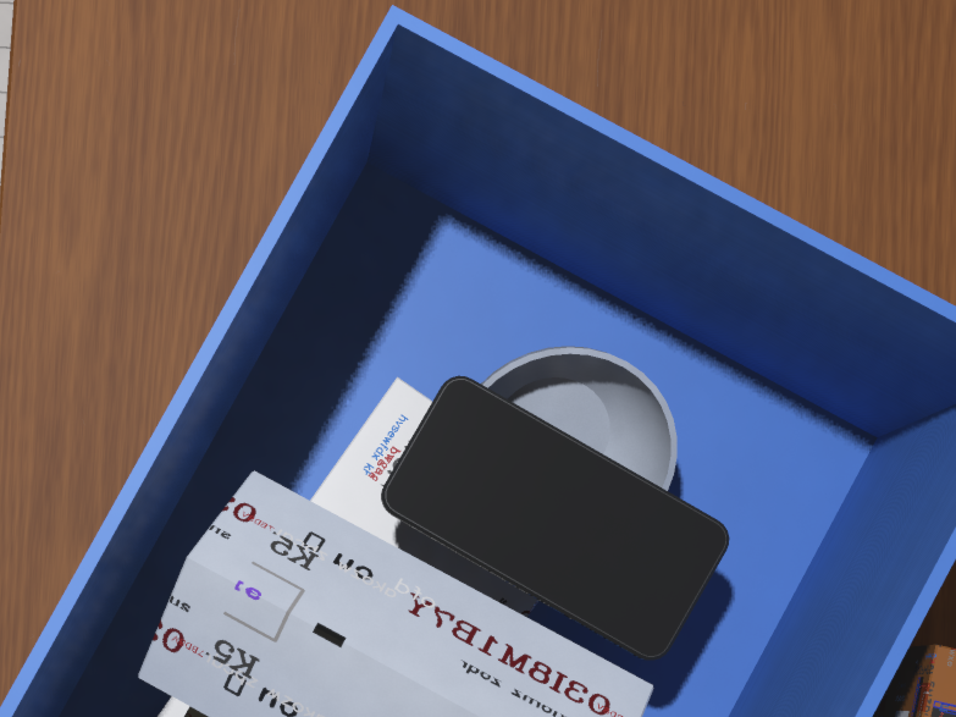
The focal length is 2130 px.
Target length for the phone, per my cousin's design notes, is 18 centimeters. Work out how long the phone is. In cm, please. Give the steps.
Depth ≈ 96.7 cm
Edges: (413, 436), (697, 600)
Size in pixels = sqrt((697 - 413)^2 + (600 - 436)^2) = 328 px
Physical size = depth * size in pixels / focal length = 96.7 * 328 / 2130 = 14.9 cm
